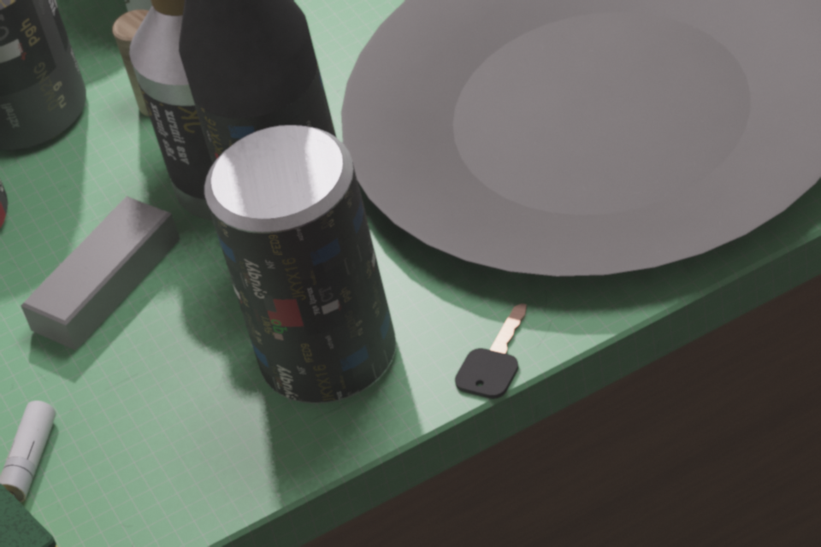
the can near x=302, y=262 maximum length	13.2 centimetres
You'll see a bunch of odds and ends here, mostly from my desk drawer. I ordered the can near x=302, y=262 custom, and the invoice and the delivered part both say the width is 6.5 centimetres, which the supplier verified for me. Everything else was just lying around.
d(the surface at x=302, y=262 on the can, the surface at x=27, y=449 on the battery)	16.8 centimetres
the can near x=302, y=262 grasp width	6.5 centimetres
